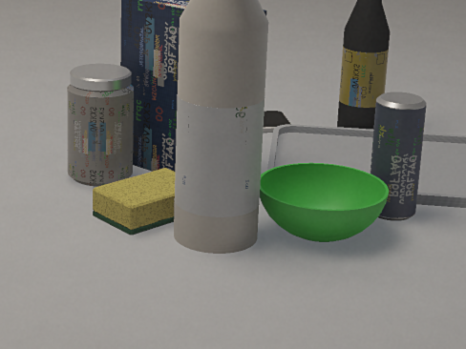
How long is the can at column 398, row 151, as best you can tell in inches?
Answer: 5.5 in
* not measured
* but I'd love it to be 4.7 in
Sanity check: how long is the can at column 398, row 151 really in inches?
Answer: 5.5 in
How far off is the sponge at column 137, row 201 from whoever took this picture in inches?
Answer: 46.4 in
